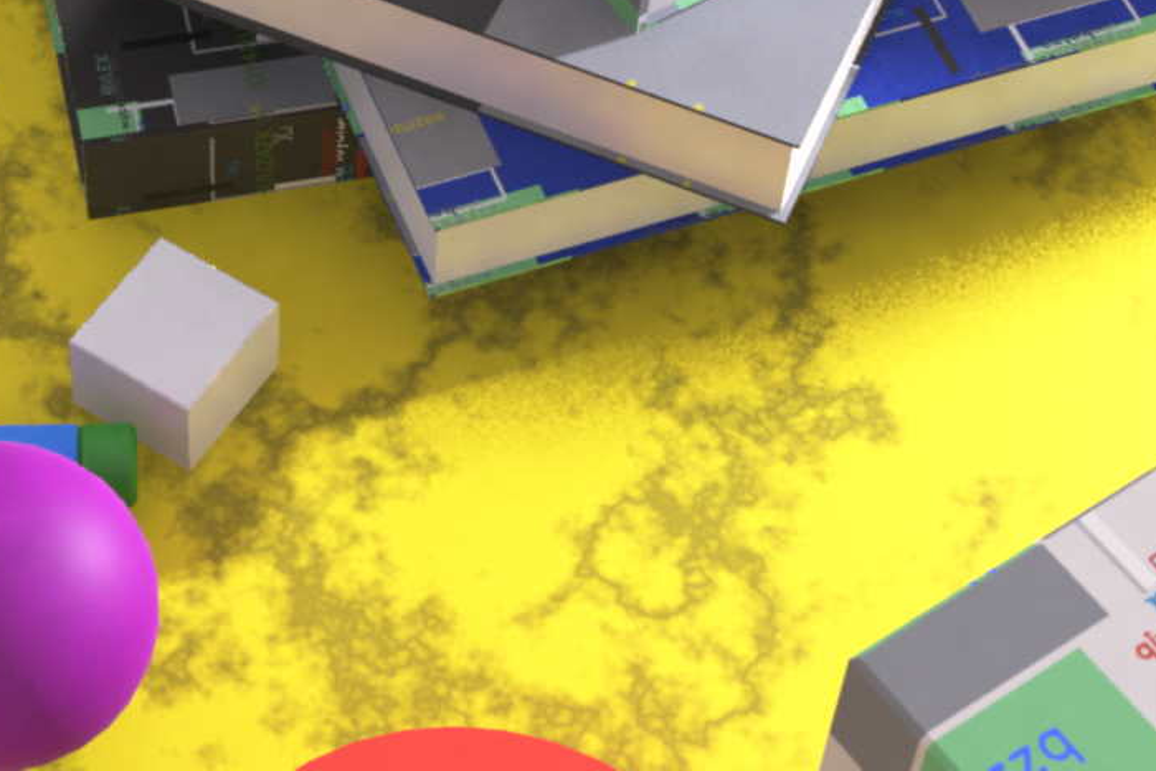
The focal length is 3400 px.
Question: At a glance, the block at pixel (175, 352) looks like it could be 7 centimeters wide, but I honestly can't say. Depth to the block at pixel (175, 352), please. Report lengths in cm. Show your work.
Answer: Real span ≈ 3.4 cm
Edges: (99, 307), (251, 397)
Apparent span = √((251 − 99)² + (397 − 307)²) = 177 px
Distance from the camera = focal length × real span / apparent span = 3400 × 3.4 / 177 = 65.3 cm
